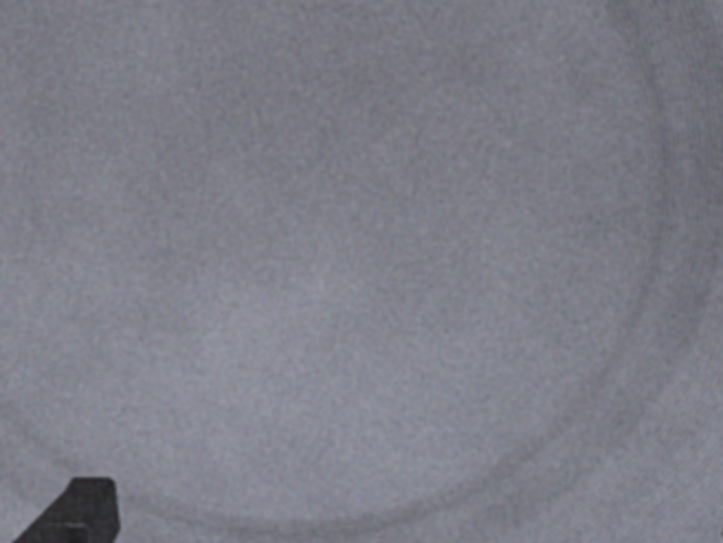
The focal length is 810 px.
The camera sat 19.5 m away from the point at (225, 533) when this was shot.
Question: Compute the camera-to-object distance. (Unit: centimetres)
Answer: It looks closer to 19.5 centimeters, so I'd double-check that 19.5 m.

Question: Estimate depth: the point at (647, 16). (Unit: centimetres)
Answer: 15.3 centimeters, roughly.

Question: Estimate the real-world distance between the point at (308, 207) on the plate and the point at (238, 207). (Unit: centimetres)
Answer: I'd say 1.4 centimeters.

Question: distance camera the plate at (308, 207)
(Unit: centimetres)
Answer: I'd estimate 16.8 centimeters.

